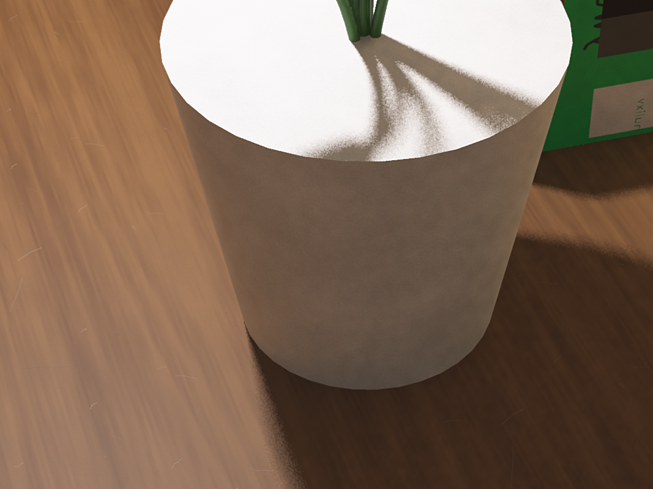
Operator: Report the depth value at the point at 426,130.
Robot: About 55.7 cm
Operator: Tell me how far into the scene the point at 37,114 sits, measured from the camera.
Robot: About 77.8 cm
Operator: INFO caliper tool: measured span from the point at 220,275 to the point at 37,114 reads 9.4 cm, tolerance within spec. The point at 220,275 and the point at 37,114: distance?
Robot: 9.4 cm
